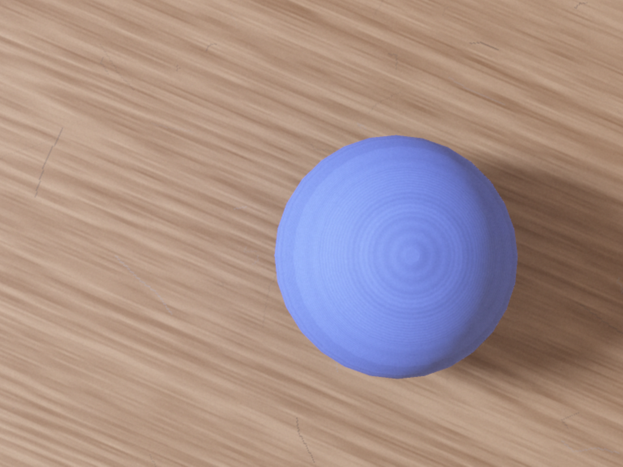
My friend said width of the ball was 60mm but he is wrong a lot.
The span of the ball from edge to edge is 47mm.
